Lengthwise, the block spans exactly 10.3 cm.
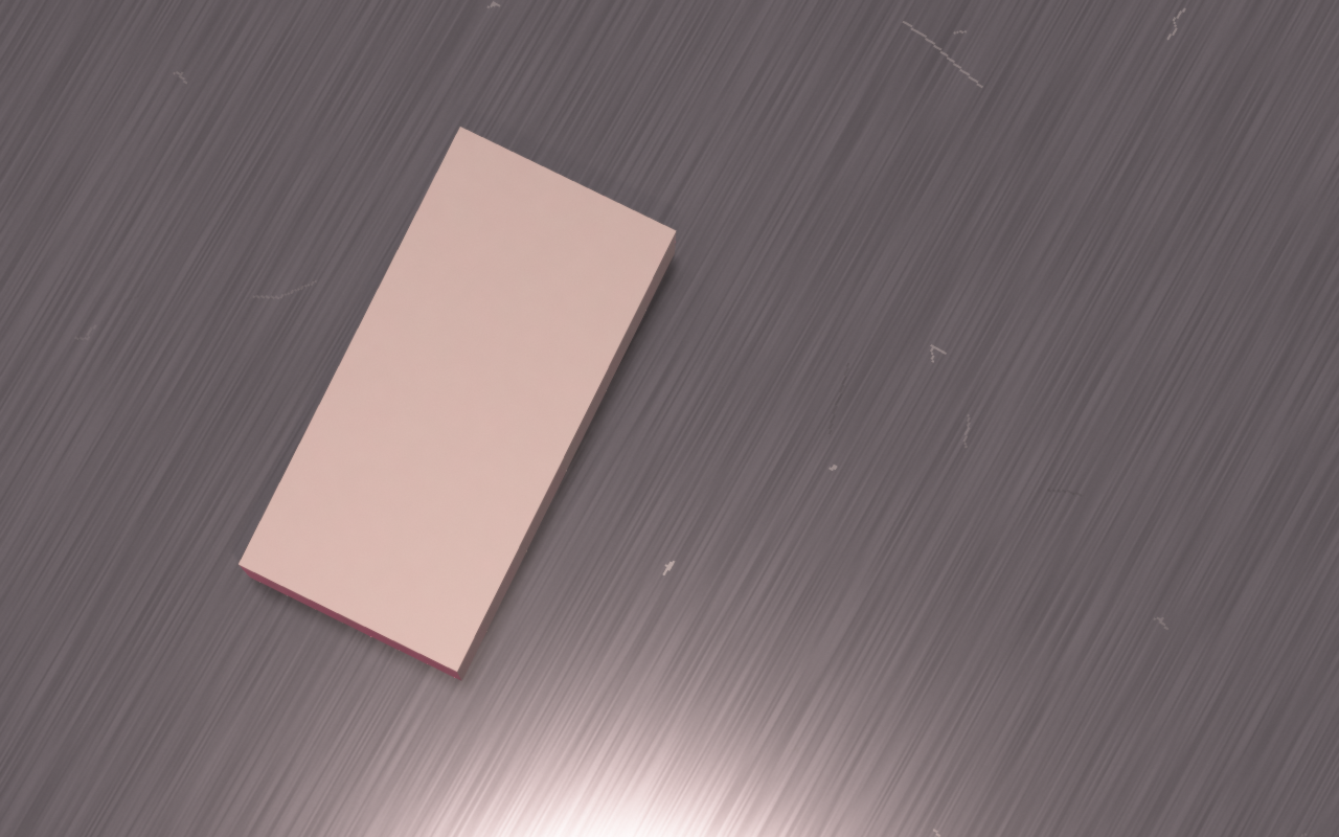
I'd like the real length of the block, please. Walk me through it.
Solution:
Physical span ≈ 10.3 cm (from the question)
So the length is 10.3 cm.
